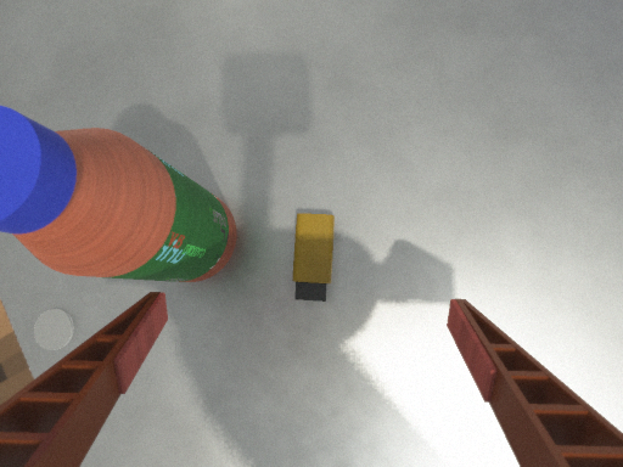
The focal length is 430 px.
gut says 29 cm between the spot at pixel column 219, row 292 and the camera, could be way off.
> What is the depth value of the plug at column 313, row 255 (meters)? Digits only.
0.212
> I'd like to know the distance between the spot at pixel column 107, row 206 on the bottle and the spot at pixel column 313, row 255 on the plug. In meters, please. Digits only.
0.108
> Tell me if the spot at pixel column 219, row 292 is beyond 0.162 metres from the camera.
Yes
